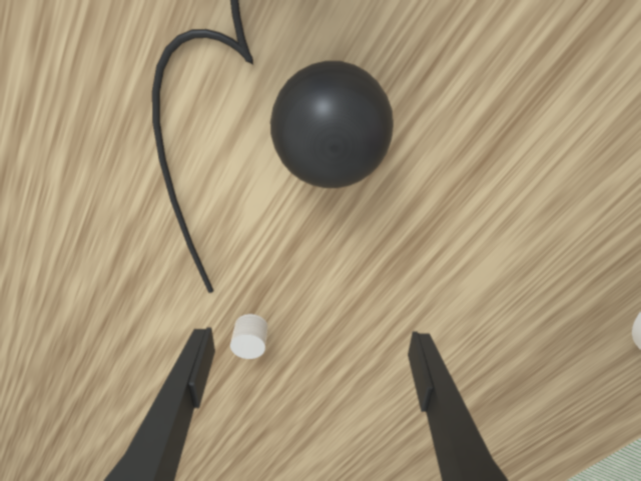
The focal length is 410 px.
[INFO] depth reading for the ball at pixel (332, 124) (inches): 7.5
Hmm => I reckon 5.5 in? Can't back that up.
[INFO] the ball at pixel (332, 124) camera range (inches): 7.5
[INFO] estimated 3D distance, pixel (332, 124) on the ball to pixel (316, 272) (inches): 5.9
